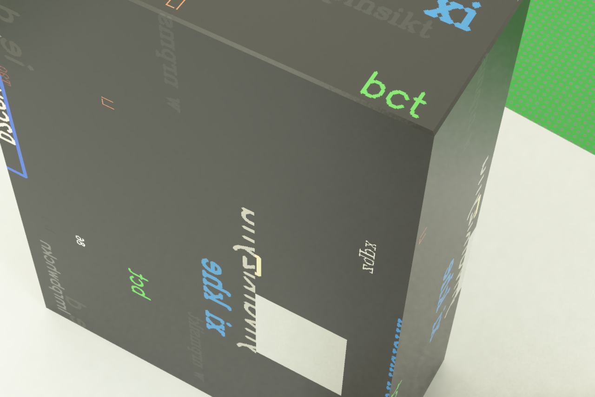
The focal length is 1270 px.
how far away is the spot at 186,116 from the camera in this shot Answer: approximately 35.5 cm
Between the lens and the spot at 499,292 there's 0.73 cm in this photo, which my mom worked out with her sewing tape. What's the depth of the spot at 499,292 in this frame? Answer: It looks closer to 52.6 cm, so I'd double-check that 0.73 cm.
